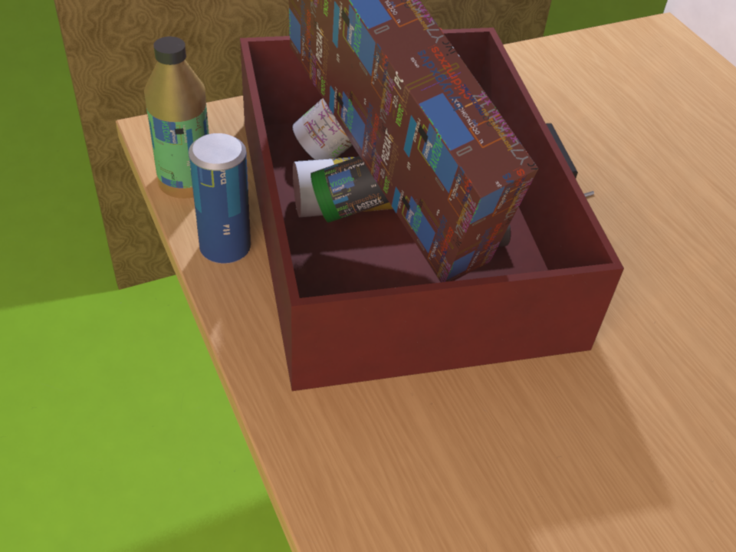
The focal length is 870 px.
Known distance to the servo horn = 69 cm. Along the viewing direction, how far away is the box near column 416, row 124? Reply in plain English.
The distance between the lens and the box near column 416, row 124 is 67.9 cm.

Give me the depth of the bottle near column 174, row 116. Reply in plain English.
Relative to the camera, the bottle near column 174, row 116 sits at a depth of 88.8 cm.

